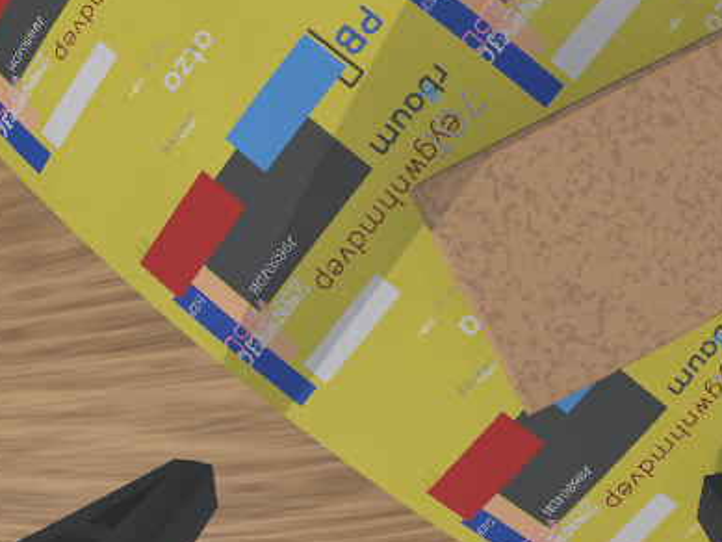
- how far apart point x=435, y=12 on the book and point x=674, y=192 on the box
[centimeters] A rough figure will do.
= 4
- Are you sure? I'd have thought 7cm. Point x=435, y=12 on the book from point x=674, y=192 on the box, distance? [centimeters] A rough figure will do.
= 4
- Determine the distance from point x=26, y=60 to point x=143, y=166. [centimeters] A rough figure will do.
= 3
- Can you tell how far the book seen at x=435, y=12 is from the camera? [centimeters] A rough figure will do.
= 9
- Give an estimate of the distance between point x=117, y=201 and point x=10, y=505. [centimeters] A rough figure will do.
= 9
